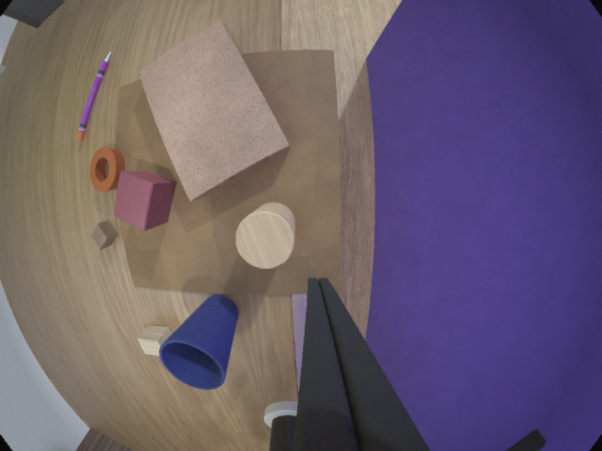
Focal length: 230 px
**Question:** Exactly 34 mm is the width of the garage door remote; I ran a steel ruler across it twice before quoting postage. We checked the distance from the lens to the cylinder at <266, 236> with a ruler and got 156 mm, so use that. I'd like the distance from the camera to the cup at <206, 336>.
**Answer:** That's 157 mm.

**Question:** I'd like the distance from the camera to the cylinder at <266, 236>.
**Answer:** It's 156 mm, as stated.

